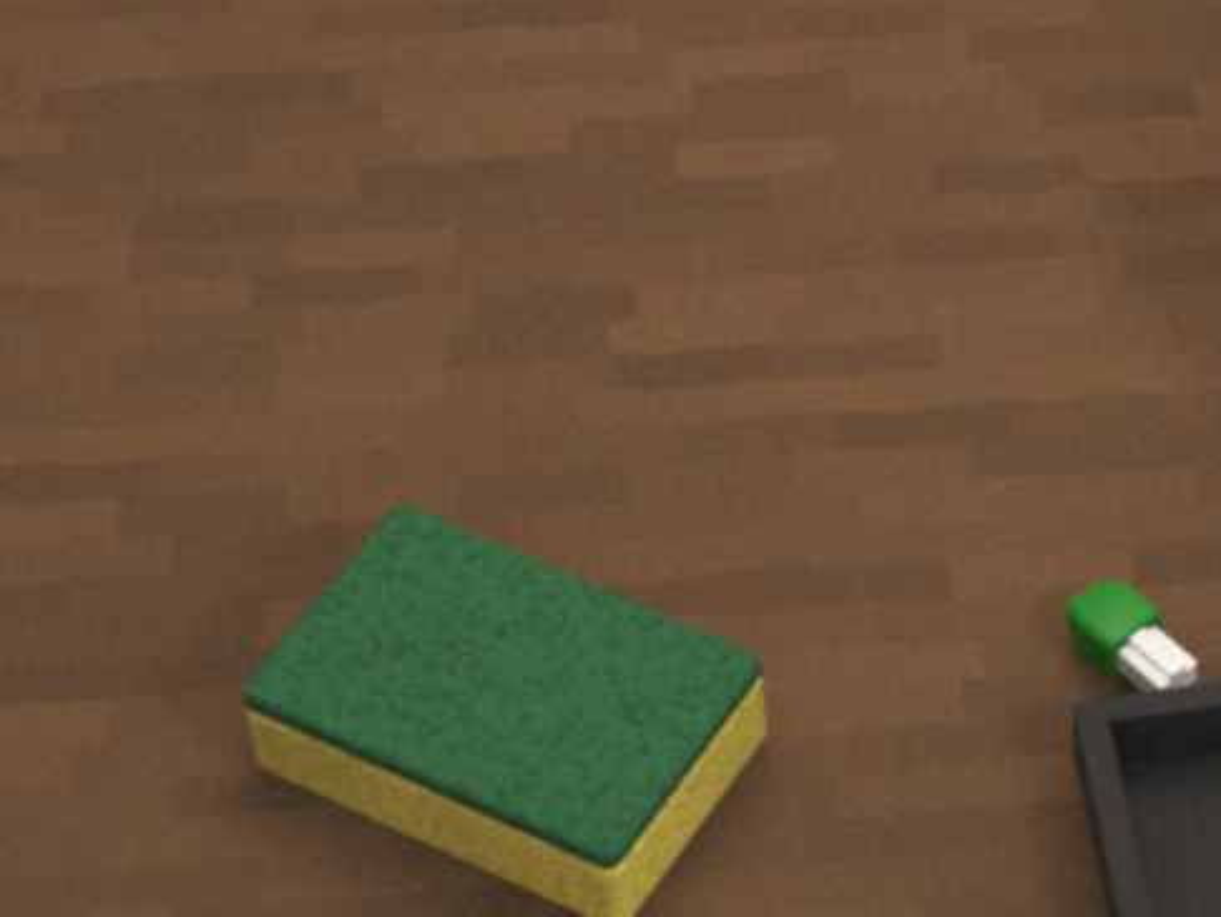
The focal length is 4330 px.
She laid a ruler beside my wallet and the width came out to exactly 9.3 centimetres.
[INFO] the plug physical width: 2 centimetres
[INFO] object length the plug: 3.3 centimetres
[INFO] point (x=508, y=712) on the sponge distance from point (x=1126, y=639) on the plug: 14.6 centimetres
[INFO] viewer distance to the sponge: 98.3 centimetres
